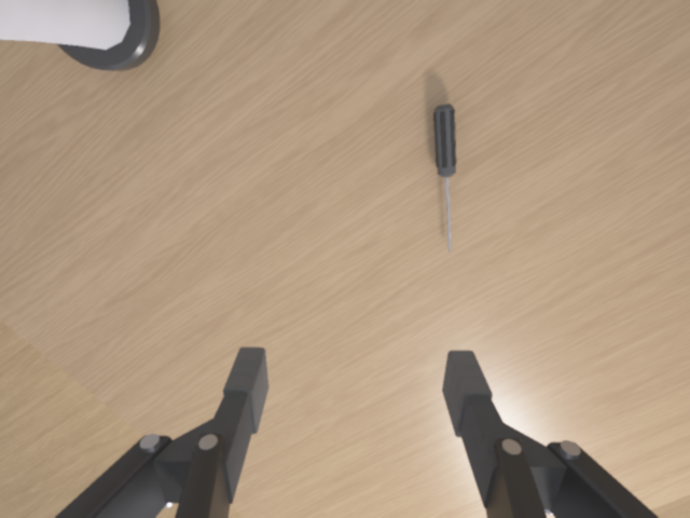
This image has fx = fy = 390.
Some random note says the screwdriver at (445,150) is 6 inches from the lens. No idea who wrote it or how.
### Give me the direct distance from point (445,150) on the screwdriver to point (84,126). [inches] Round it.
13

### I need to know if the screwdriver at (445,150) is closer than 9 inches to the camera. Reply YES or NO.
NO

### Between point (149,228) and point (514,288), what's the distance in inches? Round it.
16

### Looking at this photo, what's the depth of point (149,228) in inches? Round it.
16

